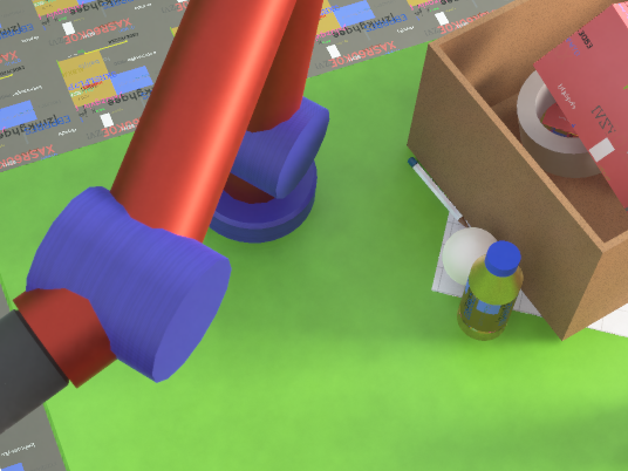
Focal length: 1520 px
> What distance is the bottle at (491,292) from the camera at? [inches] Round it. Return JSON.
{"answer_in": 55}
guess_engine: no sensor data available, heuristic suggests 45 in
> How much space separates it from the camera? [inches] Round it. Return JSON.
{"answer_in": 55}
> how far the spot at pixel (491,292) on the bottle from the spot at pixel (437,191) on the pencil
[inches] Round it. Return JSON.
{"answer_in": 7}
